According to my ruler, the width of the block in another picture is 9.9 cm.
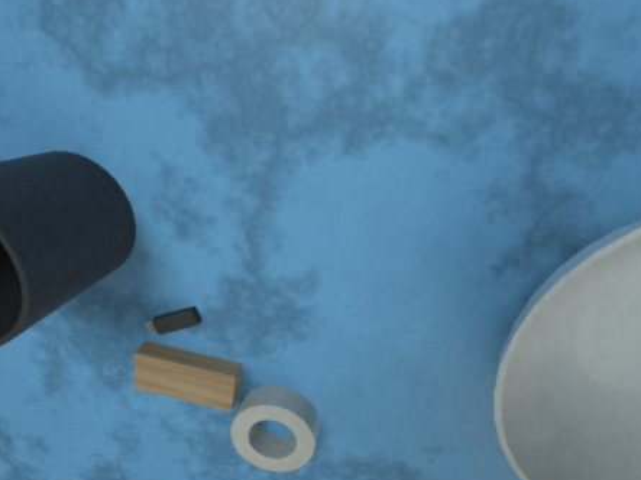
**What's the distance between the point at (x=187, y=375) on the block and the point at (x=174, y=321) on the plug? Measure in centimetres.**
3.5

